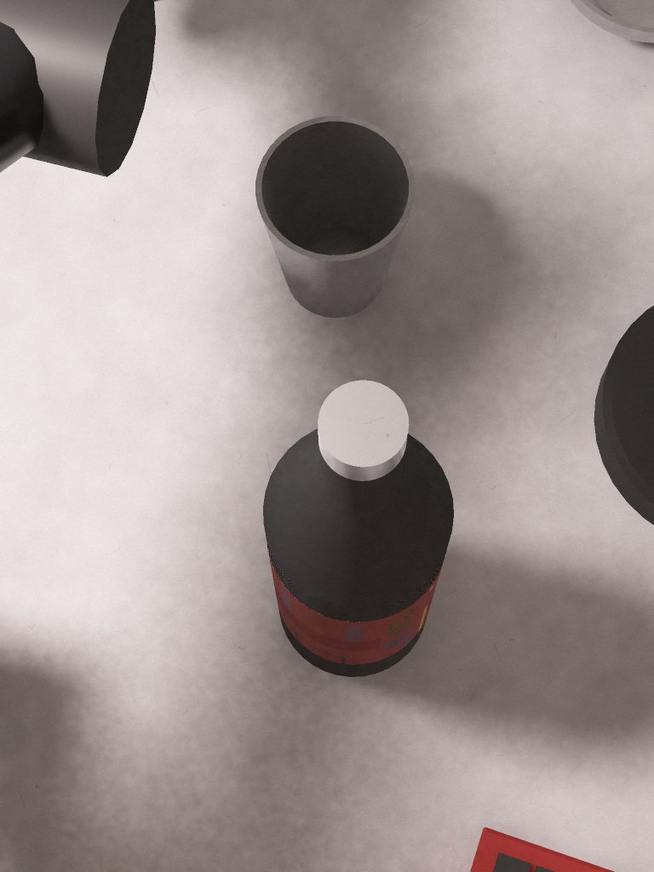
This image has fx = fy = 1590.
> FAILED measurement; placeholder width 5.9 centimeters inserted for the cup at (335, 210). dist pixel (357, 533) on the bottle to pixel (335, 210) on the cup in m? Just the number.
0.308
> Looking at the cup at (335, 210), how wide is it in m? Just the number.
0.074
